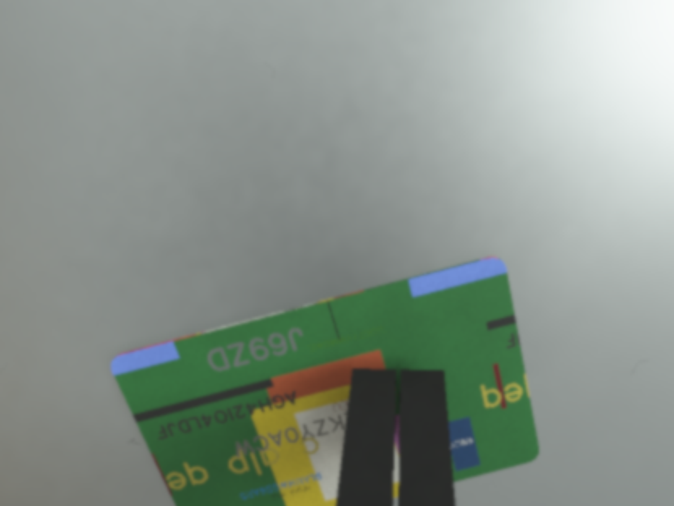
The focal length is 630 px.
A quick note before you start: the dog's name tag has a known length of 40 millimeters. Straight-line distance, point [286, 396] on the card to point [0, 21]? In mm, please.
Close to 88 millimeters.

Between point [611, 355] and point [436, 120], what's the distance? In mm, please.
About 68 millimeters.

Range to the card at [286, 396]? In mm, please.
That's 140 millimeters.

